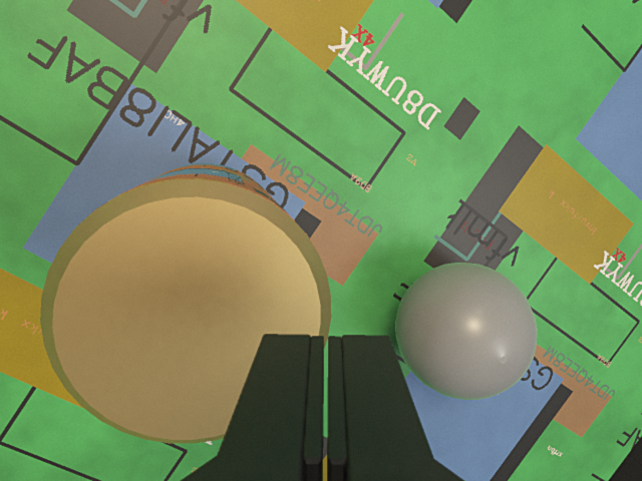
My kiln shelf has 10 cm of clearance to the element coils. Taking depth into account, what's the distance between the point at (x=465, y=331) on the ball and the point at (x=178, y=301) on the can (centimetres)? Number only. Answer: 12.8
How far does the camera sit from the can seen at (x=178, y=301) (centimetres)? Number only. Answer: 11.2
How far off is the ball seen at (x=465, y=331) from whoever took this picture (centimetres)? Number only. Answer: 19
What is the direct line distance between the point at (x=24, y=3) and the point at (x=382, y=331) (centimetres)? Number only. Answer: 22.7
